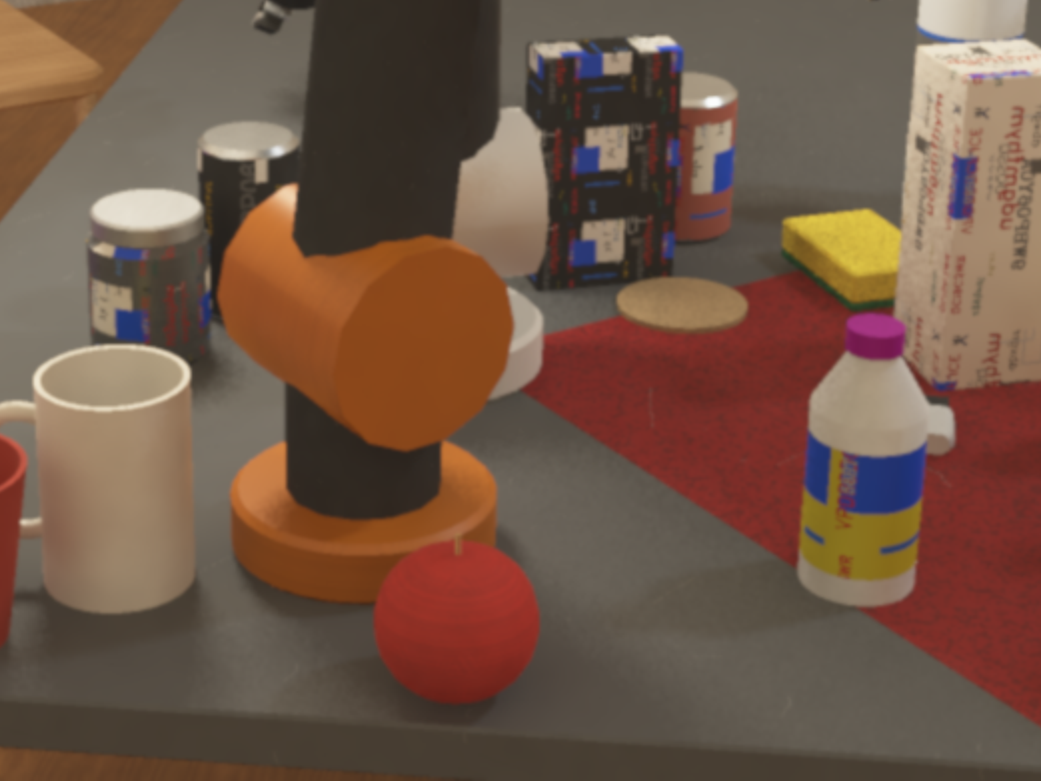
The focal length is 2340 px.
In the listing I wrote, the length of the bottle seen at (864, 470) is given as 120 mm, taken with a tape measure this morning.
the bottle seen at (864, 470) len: 120 mm
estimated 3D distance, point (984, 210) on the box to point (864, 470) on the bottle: 230 mm
